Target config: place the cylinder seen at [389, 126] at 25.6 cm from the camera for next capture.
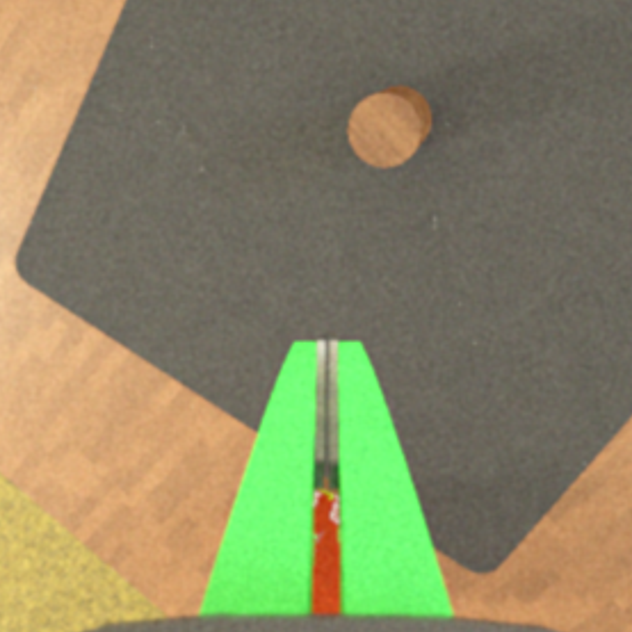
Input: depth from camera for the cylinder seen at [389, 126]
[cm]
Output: 29.4 cm
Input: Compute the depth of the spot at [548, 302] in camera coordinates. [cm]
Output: 34.6 cm
